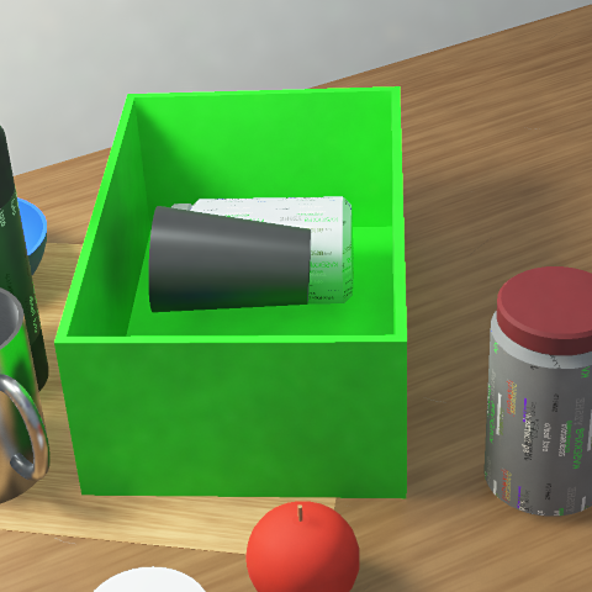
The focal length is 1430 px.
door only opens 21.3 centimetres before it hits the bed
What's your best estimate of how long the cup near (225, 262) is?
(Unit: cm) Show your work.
Depth ≈ 91.9 cm
Endpoints: (150, 258), (309, 267)
Apparent span = √((309 - 150)² + (267 - 258)²) = 159 px
Physical span = depth · apparent span / focal length = 91.9 · 159 / 1430 = 10.2 cm
